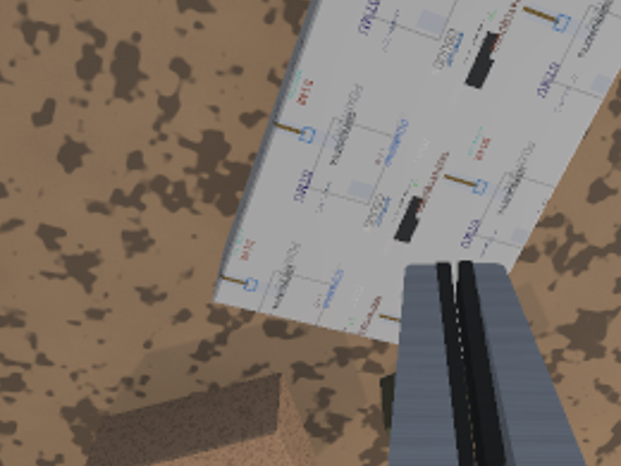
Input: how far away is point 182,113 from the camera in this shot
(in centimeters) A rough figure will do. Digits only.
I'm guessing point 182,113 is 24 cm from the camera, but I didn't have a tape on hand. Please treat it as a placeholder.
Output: 20
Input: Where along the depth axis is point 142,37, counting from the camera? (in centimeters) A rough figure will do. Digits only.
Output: 19
